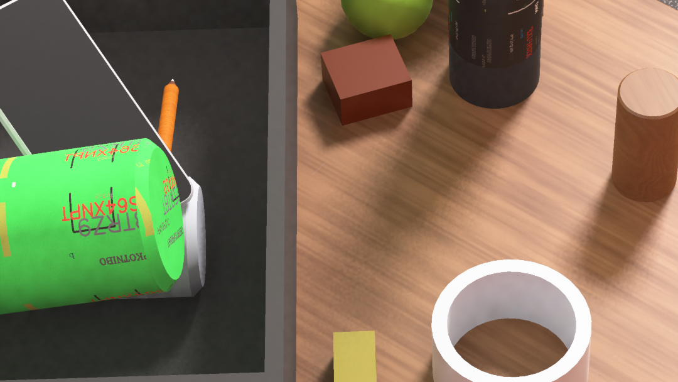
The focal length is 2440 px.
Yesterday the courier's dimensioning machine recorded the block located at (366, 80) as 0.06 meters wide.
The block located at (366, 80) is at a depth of 1.78 meters.
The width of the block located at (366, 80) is 0.06 meters.
